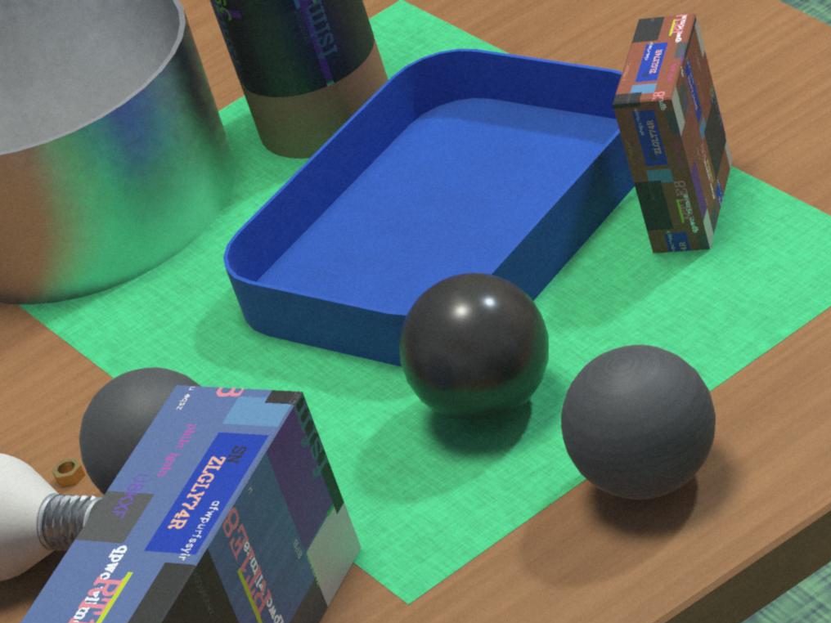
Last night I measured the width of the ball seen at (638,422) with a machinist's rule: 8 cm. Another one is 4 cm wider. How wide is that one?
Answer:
12 cm
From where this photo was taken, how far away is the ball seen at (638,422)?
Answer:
151 cm
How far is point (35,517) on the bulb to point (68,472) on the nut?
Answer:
10 cm
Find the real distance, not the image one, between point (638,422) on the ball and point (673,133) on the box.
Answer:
23 cm
